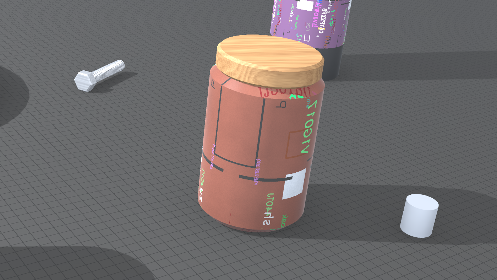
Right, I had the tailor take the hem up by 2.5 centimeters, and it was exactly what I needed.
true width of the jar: 7.9 centimeters
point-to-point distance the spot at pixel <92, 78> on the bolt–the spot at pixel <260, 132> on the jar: 29.7 centimeters
